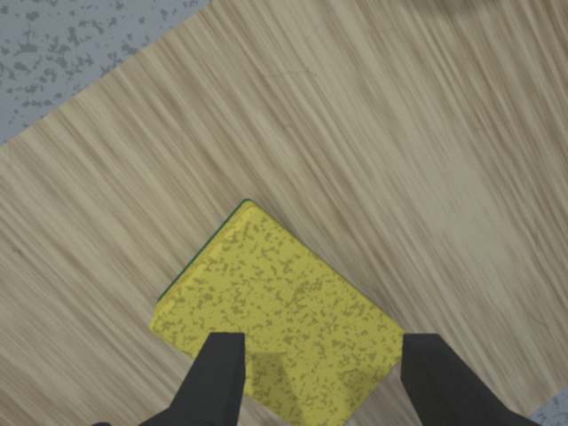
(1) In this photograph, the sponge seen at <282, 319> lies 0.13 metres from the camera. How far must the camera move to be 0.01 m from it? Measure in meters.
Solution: 0.12 m
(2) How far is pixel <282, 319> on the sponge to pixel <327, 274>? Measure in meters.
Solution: ~0.022 m
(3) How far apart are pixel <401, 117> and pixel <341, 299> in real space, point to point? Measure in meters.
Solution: ~0.075 m
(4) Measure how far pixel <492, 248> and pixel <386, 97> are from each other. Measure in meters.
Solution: ~0.083 m
